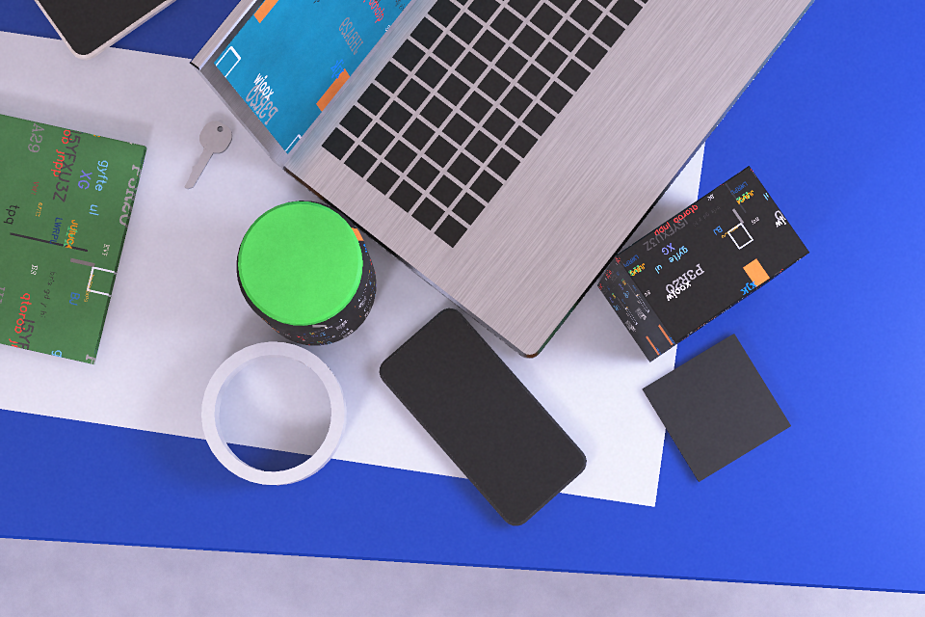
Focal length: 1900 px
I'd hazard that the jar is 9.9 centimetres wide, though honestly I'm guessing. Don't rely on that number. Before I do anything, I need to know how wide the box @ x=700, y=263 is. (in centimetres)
Around 6.2 centimetres.

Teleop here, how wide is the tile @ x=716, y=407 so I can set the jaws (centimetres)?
Around 7.2 centimetres.

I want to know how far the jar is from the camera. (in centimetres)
Around 113.5 centimetres.

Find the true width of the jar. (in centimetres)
Around 7.9 centimetres.

